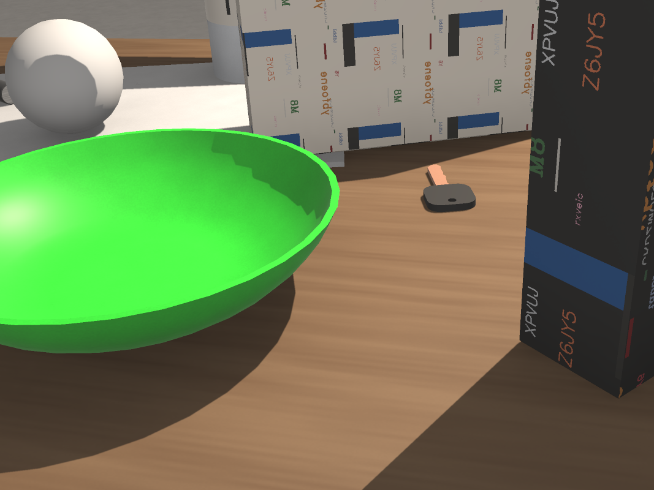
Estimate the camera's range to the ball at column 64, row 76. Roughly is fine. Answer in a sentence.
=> Relative to the camera, the ball at column 64, row 76 sits at a depth of 46 cm.
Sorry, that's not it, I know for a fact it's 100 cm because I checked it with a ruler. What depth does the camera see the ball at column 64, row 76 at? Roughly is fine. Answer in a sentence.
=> The depth of the ball at column 64, row 76 is 100 cm.
